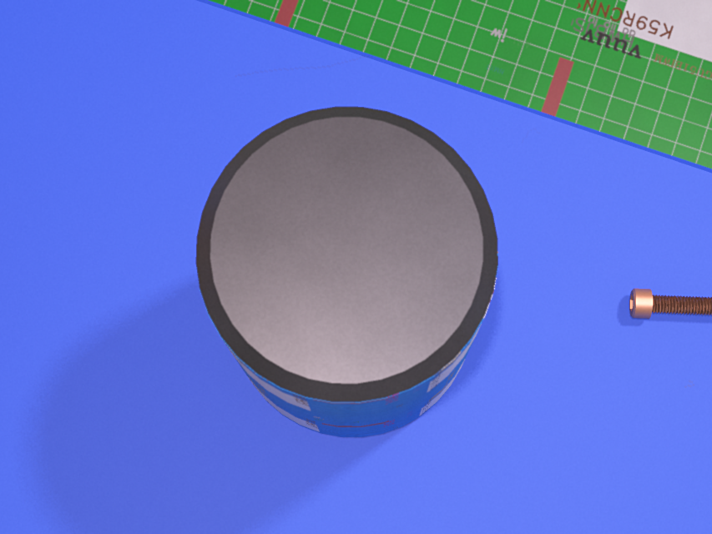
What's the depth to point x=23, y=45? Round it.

roughly 48cm

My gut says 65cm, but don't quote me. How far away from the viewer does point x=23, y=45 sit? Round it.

roughly 48cm

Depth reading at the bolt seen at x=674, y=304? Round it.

roughly 45cm

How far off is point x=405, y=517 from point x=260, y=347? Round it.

roughly 12cm

